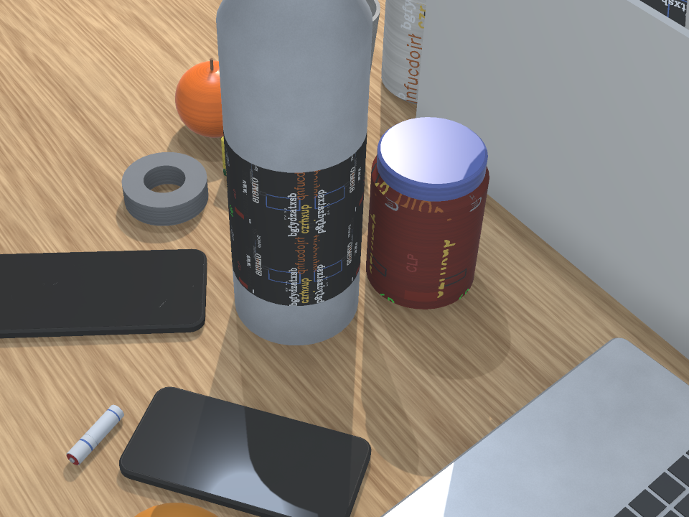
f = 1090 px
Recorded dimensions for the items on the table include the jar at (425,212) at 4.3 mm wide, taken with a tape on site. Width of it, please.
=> That 4.3 mm doesn't fit this picture. I'd estimate 76 mm.
